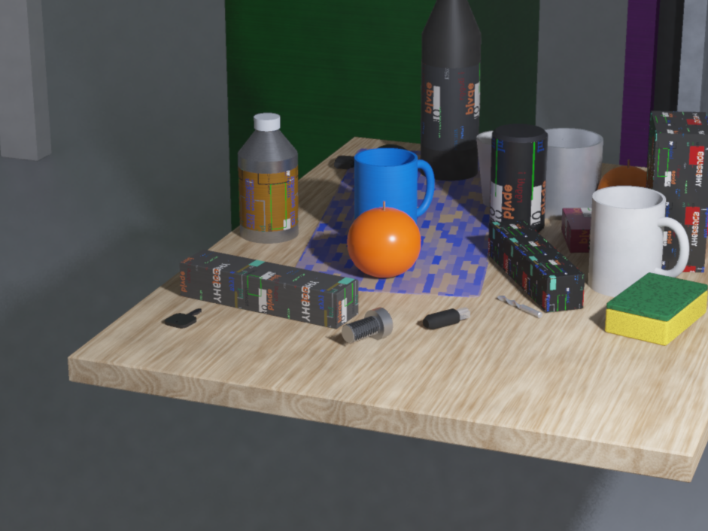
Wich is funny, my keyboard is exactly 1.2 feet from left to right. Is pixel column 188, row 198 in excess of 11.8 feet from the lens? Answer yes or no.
yes
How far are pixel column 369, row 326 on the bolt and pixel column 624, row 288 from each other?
1 foot
